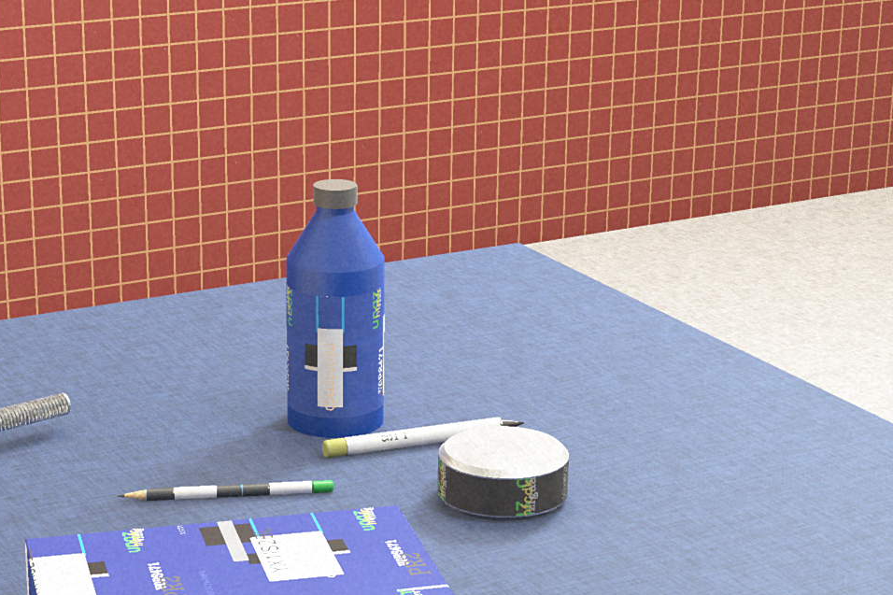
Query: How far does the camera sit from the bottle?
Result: 1.54 metres
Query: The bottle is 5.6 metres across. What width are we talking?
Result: About 0.07 metres, going by the photo. Is 5.6 metres a typo?
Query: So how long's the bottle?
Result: 0.18 metres
